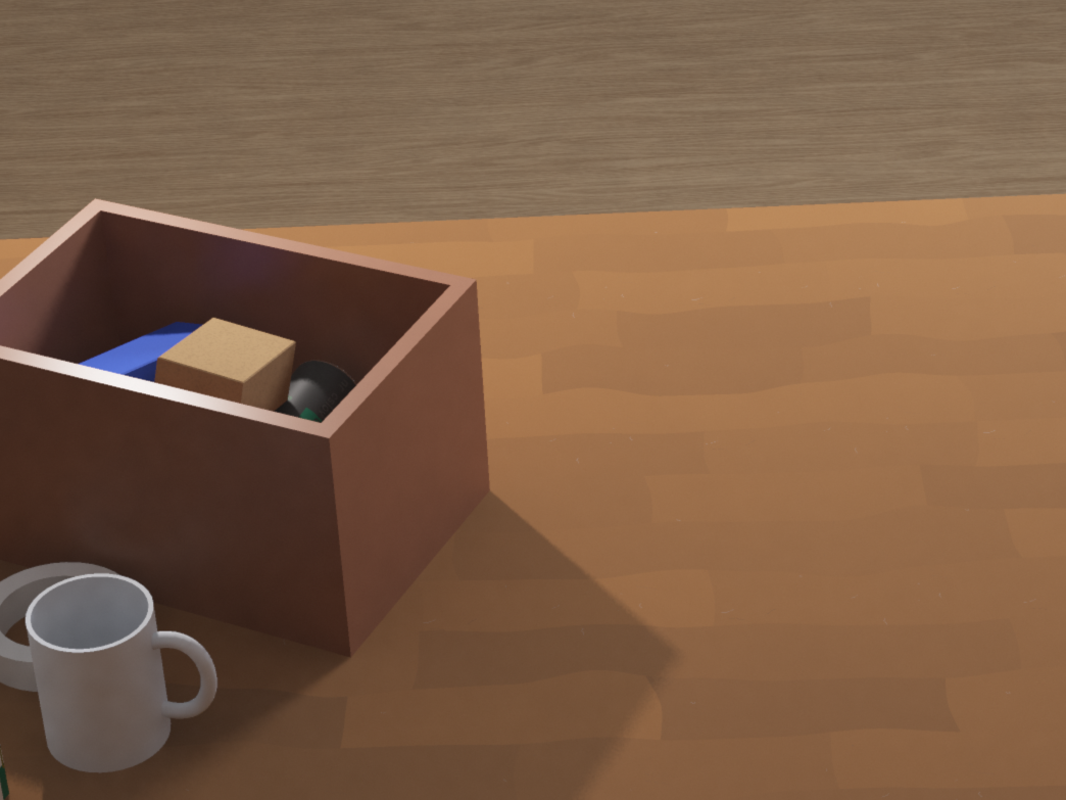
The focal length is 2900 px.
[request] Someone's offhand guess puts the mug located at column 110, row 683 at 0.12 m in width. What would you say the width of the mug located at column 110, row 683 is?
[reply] 0.1 m
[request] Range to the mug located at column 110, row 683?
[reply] 1.74 m
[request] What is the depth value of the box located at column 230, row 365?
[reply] 1.86 m
